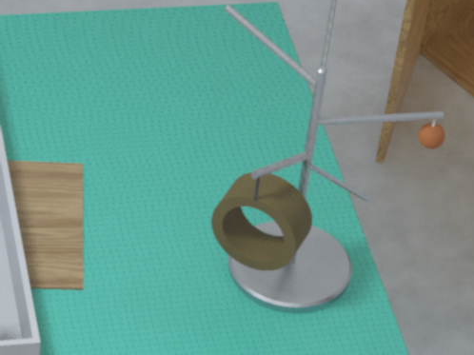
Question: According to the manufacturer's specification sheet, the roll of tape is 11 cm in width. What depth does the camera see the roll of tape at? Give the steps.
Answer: Real size ≈ 11.0 cm (as stated)
Opposite edges: (225, 194), (298, 248)
Size in pixels = √((298 - 225)² + (248 - 194)²) = 91 px
Focal length ≈ 2140 px
Distance from the camera = focal length · real size / size in pixels = 2140 · 11.0 / 91 = 258.7 cm
